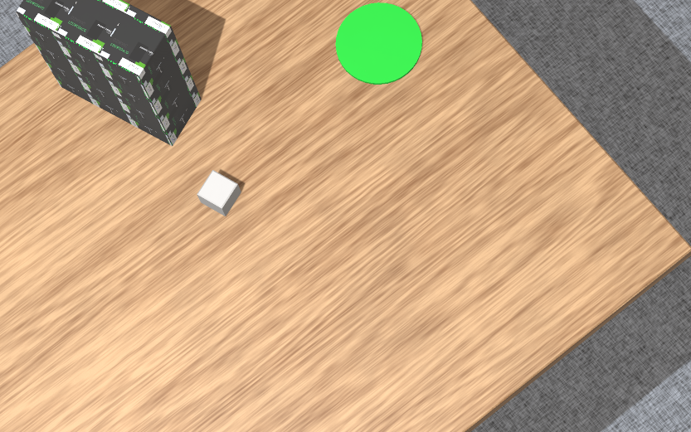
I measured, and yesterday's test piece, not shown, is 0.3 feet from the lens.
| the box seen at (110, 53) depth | 6.3 feet |
